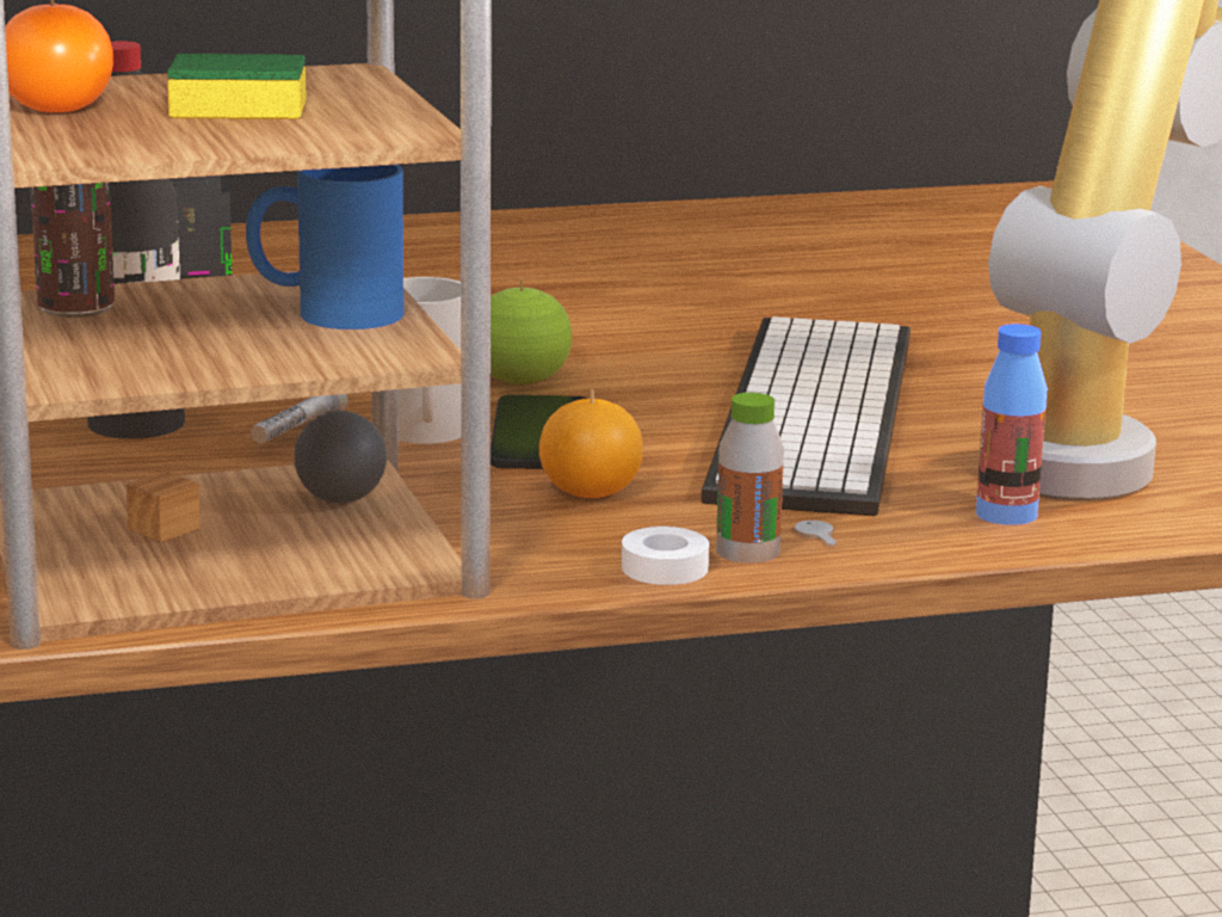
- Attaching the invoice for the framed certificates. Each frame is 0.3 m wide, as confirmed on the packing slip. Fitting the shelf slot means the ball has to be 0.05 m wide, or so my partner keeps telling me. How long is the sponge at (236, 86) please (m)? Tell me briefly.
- That's around 0.09 m.
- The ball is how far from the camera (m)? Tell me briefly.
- It's about 1.95 m away.
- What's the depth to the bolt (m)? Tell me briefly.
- Looks like 2.14 m.
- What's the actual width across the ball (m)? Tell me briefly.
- It's about 0.07 m across.
